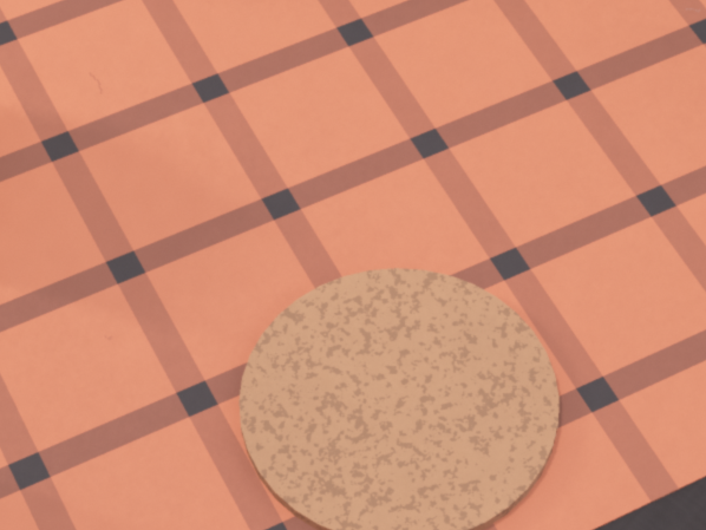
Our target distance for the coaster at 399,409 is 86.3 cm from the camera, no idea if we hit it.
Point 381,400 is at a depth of 63.1 cm.
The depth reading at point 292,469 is 61.8 cm.
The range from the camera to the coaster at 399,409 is 63 cm.
